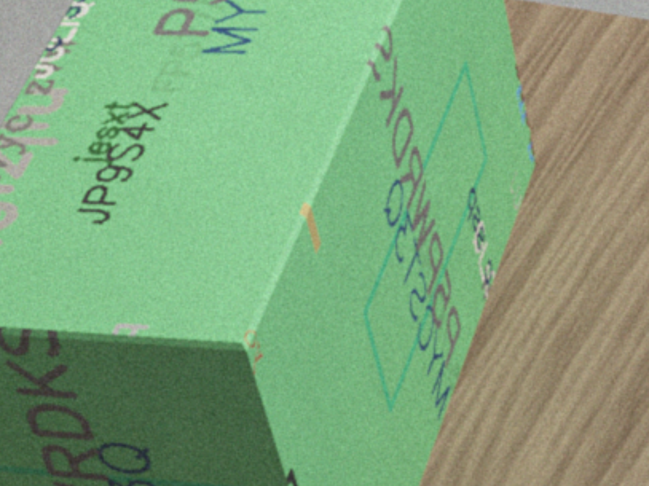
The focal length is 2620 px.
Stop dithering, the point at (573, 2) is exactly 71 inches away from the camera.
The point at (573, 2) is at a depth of 71 inches.
